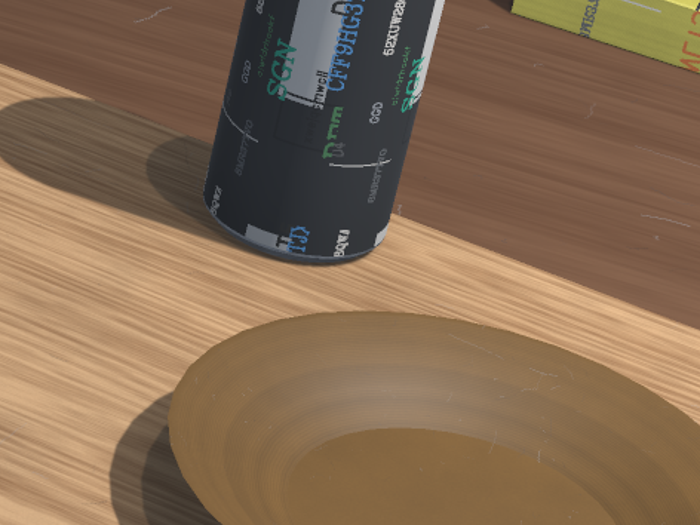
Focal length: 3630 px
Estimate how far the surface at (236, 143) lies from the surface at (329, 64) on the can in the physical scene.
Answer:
about 5 cm
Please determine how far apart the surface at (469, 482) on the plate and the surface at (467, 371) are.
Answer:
about 5.2 cm
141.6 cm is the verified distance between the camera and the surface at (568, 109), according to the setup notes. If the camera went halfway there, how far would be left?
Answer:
70.8 cm
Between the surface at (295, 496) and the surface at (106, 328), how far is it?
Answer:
about 10.8 cm
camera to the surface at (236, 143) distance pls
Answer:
about 124.4 cm
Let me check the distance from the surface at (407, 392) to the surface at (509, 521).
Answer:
about 6.7 cm
